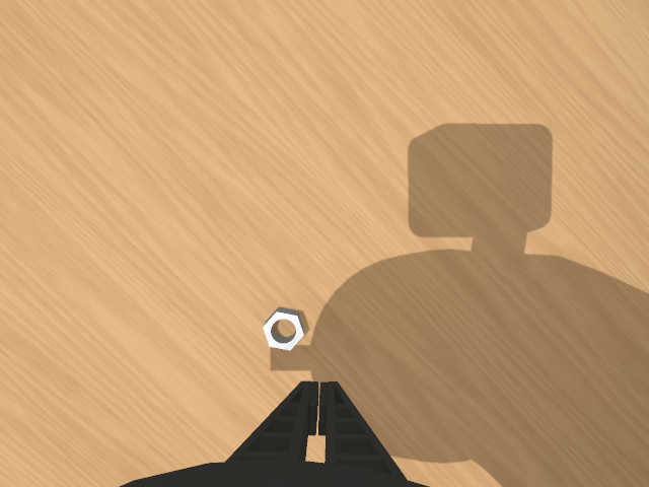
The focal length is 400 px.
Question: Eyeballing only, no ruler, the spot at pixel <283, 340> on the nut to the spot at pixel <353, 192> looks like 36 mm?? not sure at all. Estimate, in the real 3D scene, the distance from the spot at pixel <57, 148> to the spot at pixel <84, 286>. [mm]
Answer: It comes to 49 mm.

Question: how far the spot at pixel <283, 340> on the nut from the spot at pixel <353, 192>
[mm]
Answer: Looks like 59 mm.

